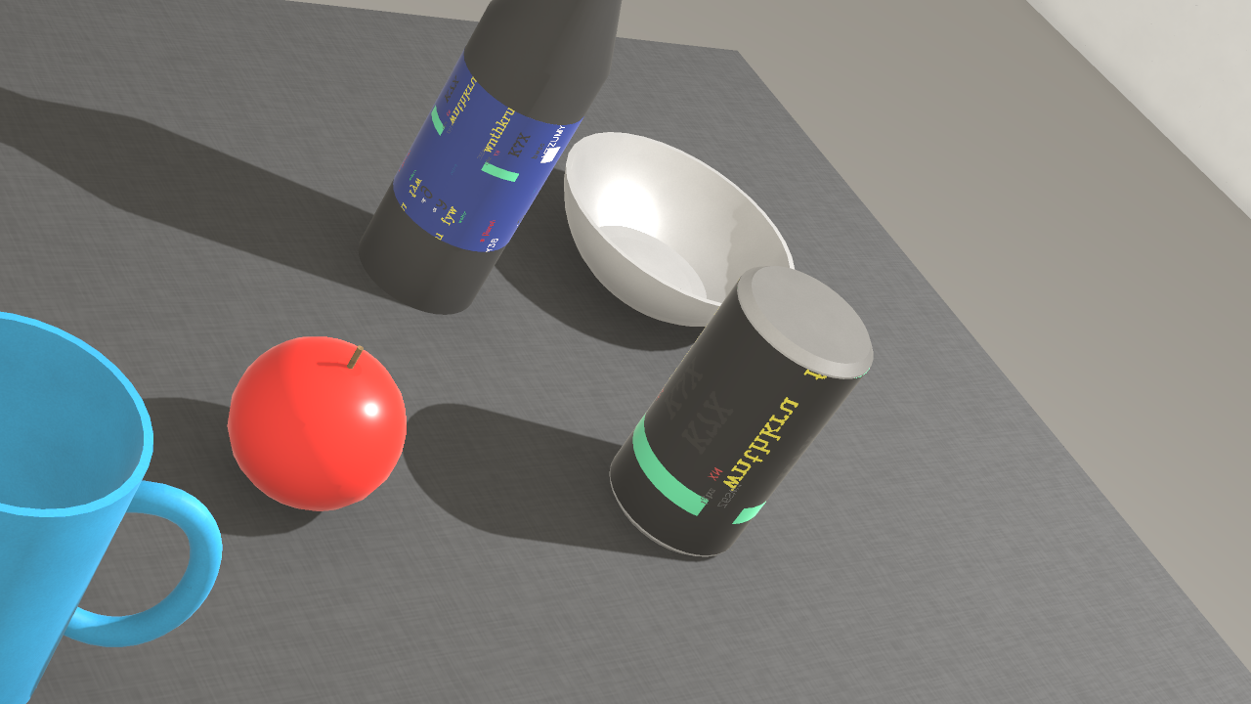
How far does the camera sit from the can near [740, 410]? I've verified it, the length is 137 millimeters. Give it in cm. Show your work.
True size = 13.7 cm (from the question)
Edges: (645, 535), (830, 288)
Apparent size = √((830 - 645)² + (535 - 288)²) = 309 px
Focal length ≈ 1920 px
Depth = focal length × true size / apparent size = 1920 × 13.7 / 309 = 85.1 cm
